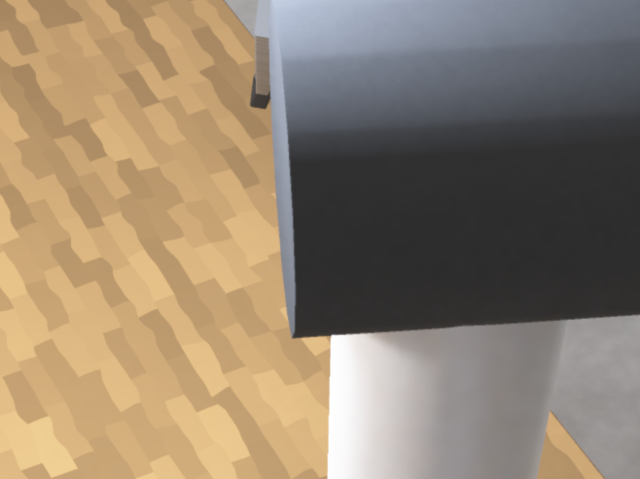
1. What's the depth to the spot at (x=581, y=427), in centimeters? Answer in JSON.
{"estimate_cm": 229.8}
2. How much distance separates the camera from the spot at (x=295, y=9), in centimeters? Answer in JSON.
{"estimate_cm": 55.7}
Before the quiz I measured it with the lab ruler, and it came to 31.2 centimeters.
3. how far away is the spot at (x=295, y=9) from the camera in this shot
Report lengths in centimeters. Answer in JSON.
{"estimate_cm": 31.2}
